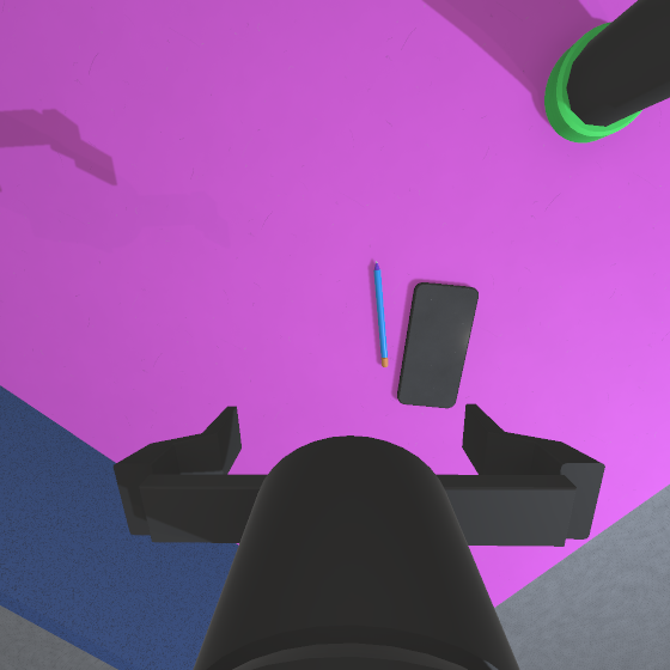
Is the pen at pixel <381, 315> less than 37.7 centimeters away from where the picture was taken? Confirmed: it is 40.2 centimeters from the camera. No.
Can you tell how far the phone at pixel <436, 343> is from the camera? 41.1 centimeters.
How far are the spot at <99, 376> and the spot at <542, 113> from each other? 66.4 centimeters.
